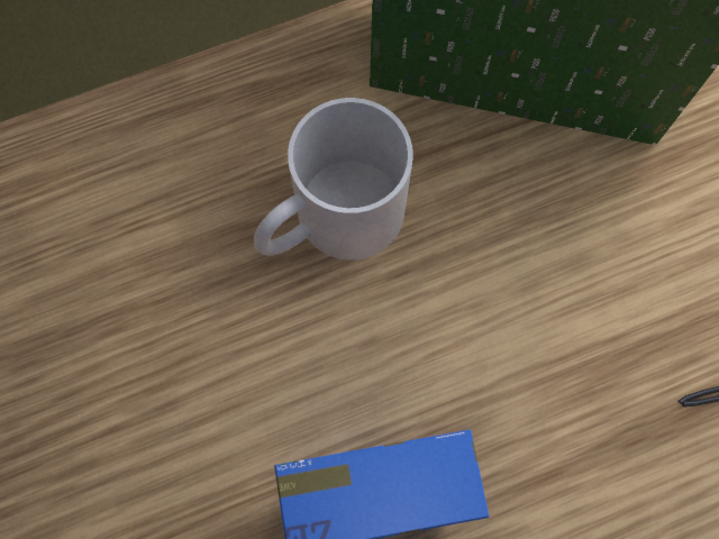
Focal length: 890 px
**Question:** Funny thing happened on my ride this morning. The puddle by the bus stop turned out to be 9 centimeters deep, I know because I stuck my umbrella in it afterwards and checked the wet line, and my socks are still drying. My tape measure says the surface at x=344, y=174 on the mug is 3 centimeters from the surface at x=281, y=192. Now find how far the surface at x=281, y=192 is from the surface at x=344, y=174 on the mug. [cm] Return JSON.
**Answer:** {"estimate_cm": 3}

